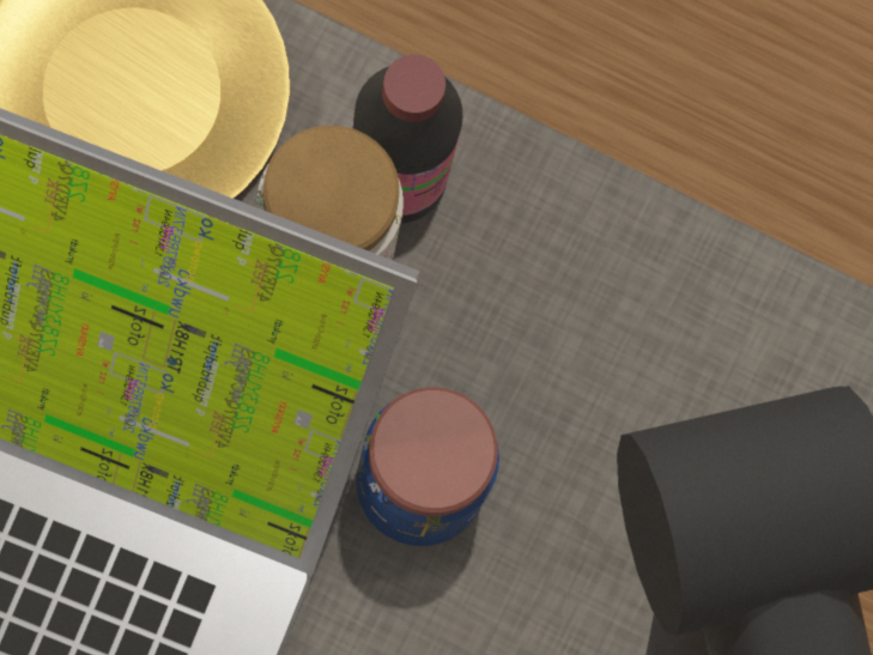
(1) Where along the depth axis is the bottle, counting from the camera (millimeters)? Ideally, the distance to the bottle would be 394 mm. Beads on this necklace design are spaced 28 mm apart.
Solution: 1053 mm
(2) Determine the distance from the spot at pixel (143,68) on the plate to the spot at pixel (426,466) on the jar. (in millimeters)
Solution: 297 mm
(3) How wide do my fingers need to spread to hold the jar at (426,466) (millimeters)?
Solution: 65 mm
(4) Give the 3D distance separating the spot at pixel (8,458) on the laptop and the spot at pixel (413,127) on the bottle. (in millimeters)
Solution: 275 mm
